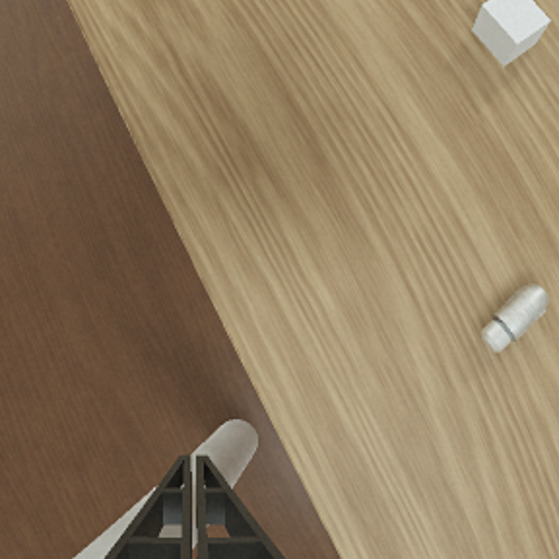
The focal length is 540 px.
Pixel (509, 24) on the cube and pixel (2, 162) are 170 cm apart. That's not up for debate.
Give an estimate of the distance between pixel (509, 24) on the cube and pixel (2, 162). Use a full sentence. Measured point to point, pixel (509, 24) on the cube and pixel (2, 162) are 170 cm apart.
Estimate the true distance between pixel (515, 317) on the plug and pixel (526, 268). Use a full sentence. The segment joining pixel (515, 317) on the plug and pixel (526, 268) has a length of 5.5 cm.
